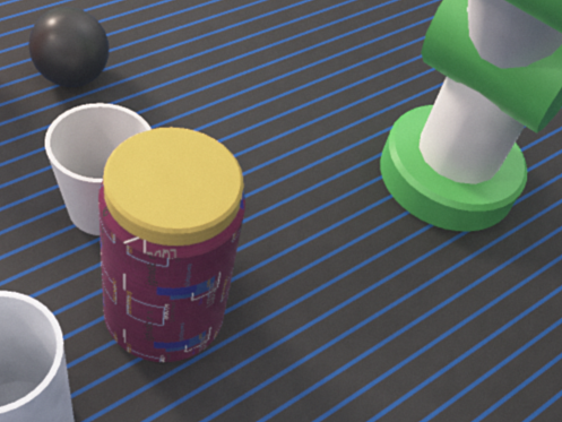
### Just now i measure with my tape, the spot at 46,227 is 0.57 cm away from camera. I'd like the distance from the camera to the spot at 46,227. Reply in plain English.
It looks closer to 0.57 meters, so I'd double-check that 0.57 cm.

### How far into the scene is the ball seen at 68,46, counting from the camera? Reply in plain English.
Roughly 0.616 meters from the viewpoint.

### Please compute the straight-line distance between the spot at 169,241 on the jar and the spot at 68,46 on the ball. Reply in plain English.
My estimate is 0.28 meters.

